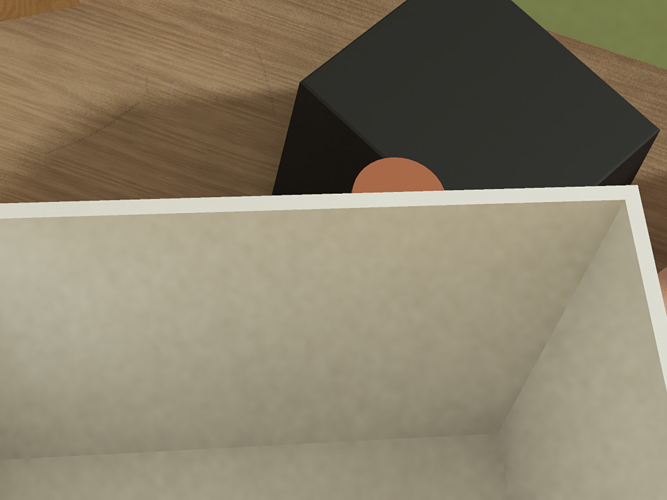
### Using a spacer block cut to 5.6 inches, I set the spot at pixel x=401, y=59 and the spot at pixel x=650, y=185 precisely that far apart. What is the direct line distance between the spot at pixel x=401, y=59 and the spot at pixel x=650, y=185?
5.6 inches

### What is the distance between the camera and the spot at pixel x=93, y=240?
22.7 inches

